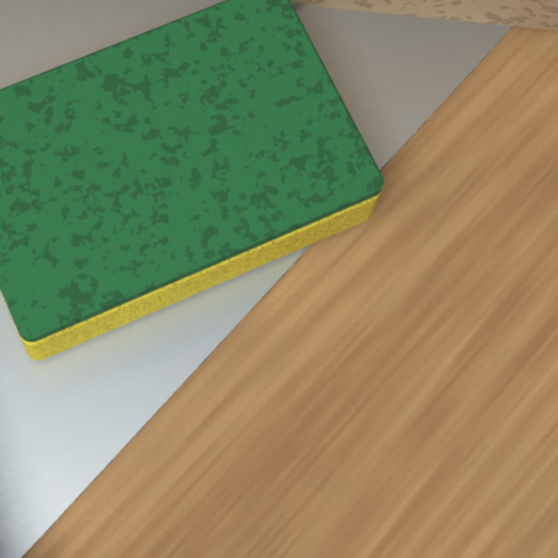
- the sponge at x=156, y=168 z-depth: 39.2 cm
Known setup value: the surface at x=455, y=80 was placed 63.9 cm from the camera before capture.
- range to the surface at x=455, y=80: 63.9 cm
